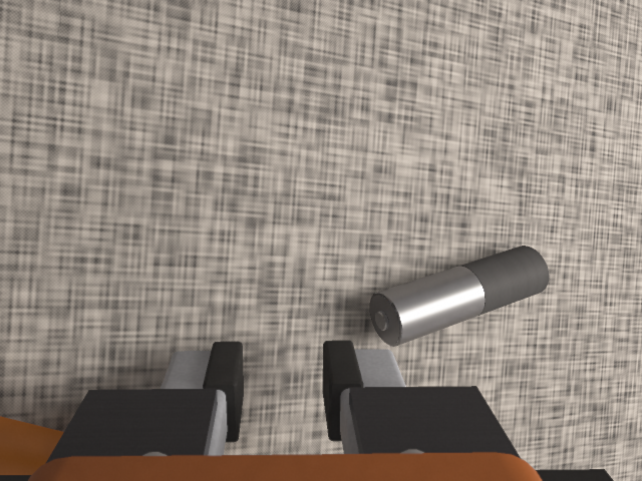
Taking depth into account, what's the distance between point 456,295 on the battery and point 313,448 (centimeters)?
5.4
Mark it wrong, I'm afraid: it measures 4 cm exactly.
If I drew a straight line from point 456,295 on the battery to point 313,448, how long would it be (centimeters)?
4
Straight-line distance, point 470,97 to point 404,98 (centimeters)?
1.7
